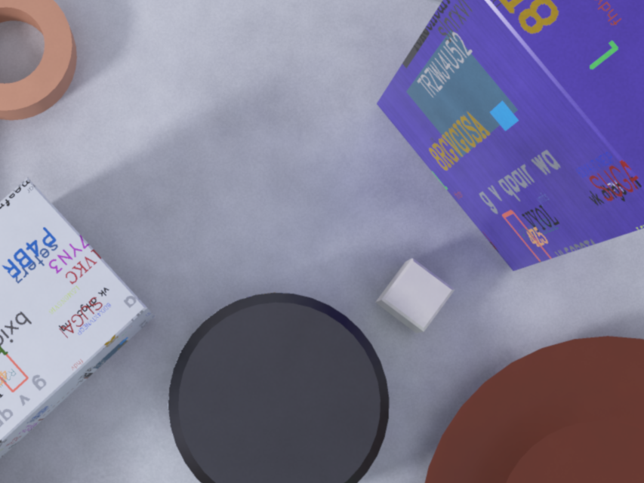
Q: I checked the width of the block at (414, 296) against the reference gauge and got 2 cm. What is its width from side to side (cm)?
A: 2 cm
